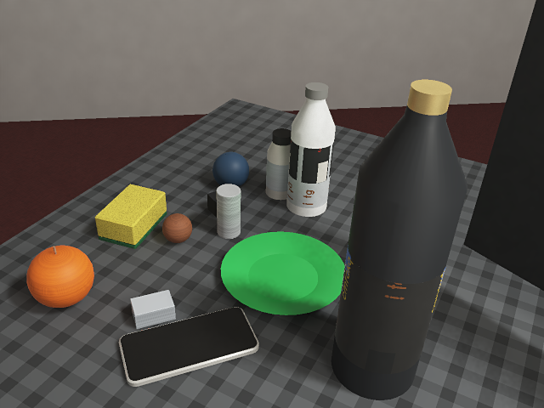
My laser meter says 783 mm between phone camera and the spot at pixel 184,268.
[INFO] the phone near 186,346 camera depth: 653 mm
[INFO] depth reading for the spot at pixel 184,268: 783 mm
